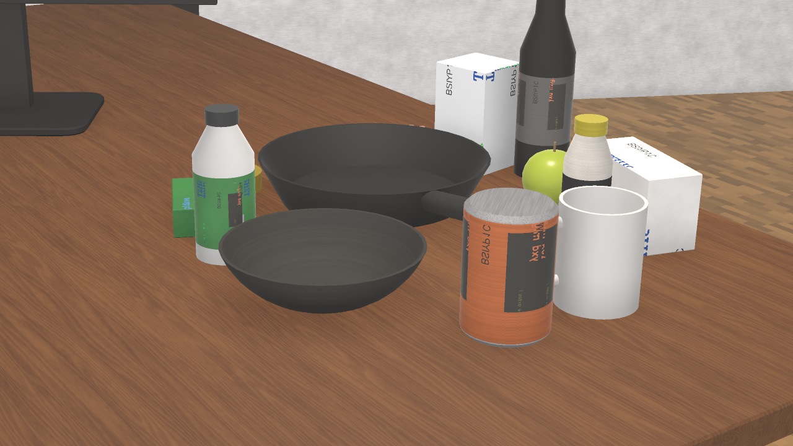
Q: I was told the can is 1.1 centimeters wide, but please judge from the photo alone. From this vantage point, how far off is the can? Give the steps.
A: Real span ~ 7.2 cm
Endpoints: (461, 265), (554, 269)
Span in the image = sqrt((554 - 461)**2 + (269 - 265)**2) = 93 px
Focal length ~ 1250 px
Depth = focal length * real span / span in the image = 1250 * 7.2 / 93 = 96.8 cm
